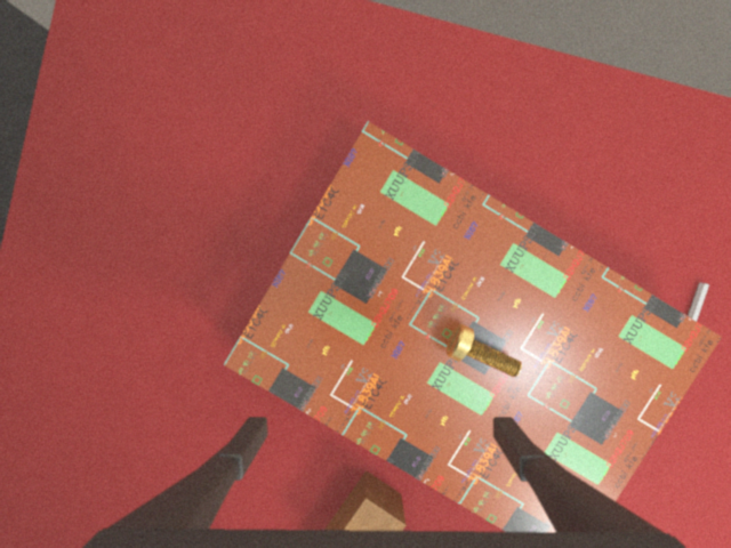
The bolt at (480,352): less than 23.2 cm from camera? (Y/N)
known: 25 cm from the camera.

N

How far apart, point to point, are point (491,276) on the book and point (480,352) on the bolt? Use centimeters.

5.1 cm

